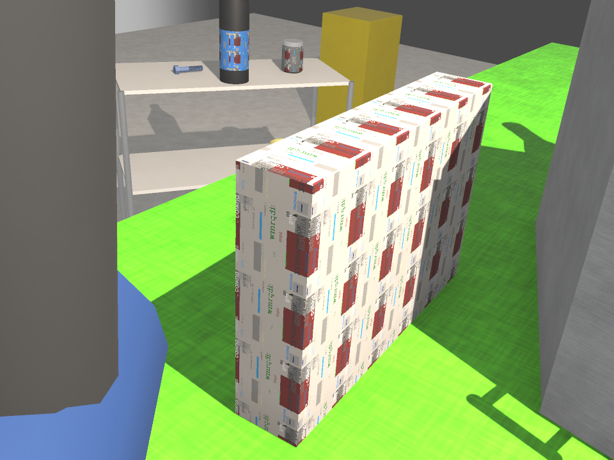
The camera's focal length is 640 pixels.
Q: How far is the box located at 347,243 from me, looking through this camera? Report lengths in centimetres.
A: Approximately 39.9 cm.
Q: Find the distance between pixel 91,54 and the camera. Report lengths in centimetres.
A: Approximately 14.8 cm.
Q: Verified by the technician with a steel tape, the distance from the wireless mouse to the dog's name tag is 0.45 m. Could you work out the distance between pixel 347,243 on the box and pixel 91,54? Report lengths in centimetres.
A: Approximately 26.6 cm.
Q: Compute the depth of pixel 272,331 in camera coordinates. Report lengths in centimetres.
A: Approximately 40.1 cm.
